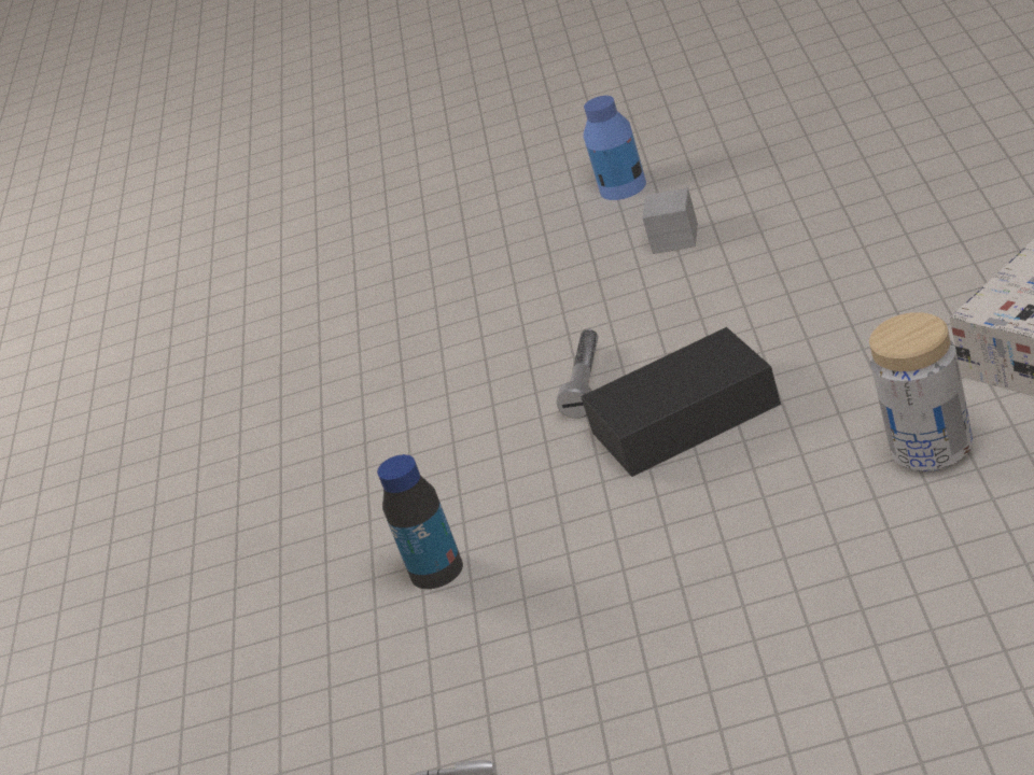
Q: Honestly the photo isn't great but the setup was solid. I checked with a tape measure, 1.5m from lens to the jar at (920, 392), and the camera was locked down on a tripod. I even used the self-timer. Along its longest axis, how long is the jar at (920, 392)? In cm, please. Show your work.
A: Distance from the camera = 150.0 cm, as given
Endpoints: (904, 314), (935, 470)
Apparent span = √((935 - 904)² + (470 - 314)²) = 159 px
Focal length ≈ 2030 px
True span = distance from the camera × apparent span / focal length = 150.0 × 159 / 2030 = 11.7 cm
